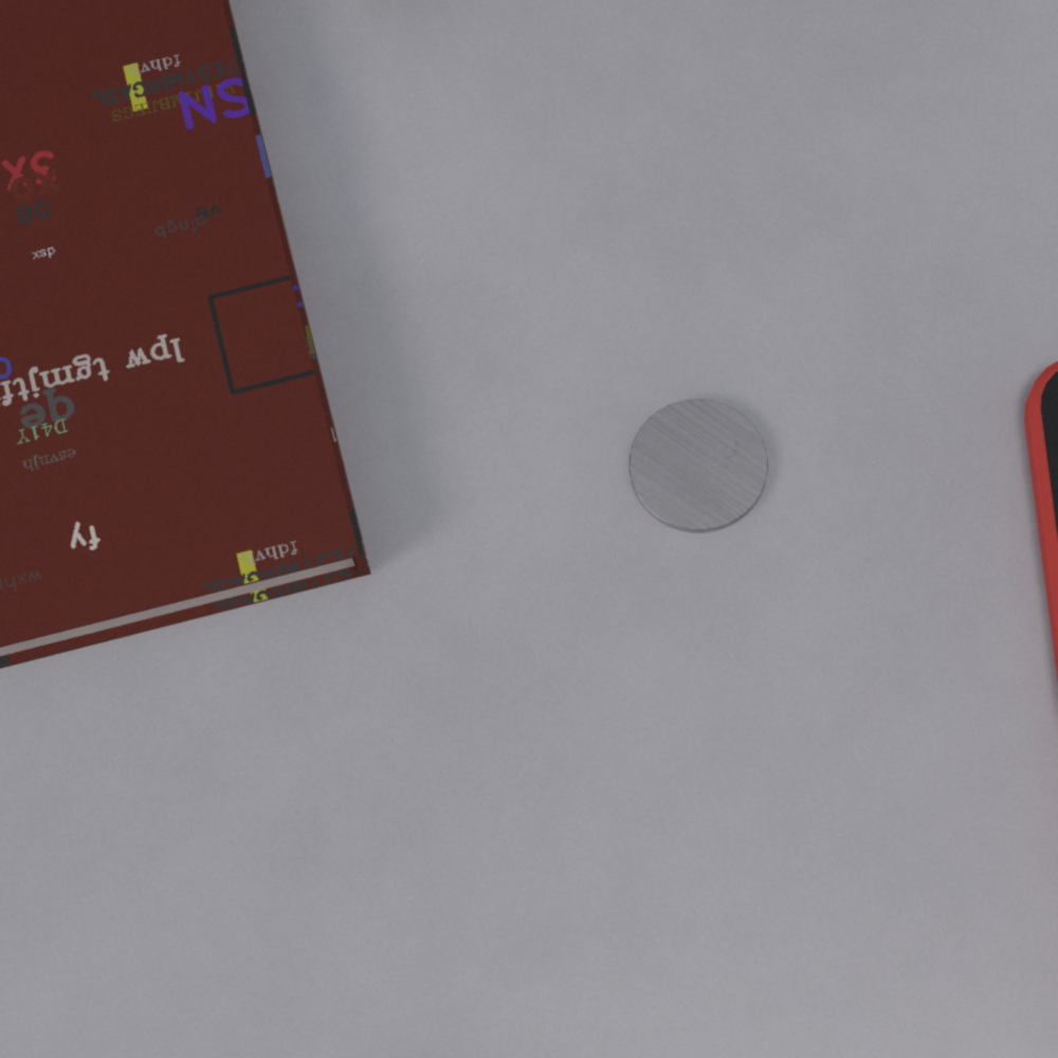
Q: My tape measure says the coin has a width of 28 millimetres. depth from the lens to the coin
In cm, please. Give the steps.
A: True size ≈ 2.8 cm (given)
Edges: (630, 466), (767, 466)
Size in pixels = 767 - 630 = 137 px
Focal length ≈ 2640 px
Distance from the camera = focal length * true size / size in pixels = 2640 * 2.8 / 137 = 54.0 cm
